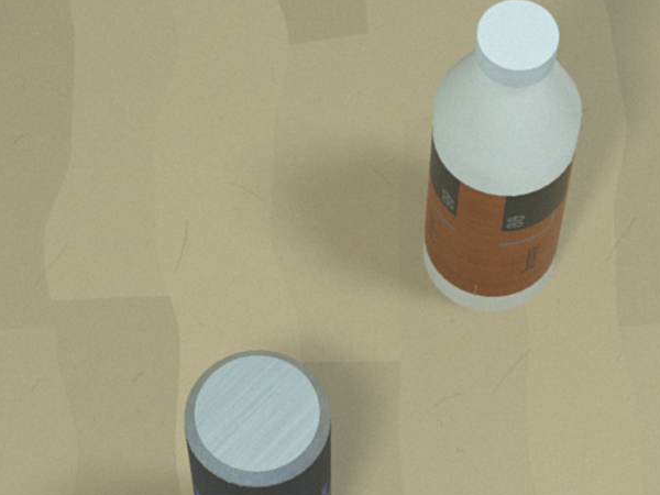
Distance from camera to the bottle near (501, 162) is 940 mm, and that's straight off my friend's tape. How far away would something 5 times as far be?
4700 mm.
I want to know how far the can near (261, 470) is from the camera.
About 884 mm.
